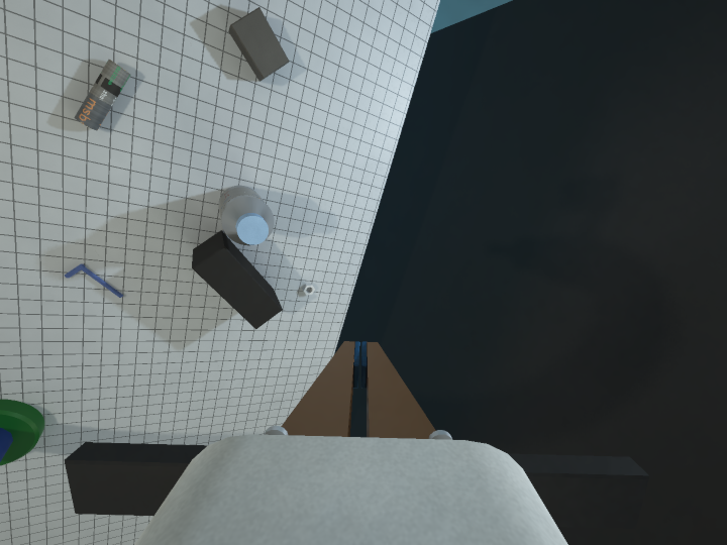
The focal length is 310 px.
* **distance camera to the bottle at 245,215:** 306 millimeters
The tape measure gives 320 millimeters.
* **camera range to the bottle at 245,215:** 320 millimeters
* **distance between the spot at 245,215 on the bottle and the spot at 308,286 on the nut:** 200 millimeters
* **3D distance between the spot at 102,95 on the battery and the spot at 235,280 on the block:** 224 millimeters
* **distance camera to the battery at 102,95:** 306 millimeters
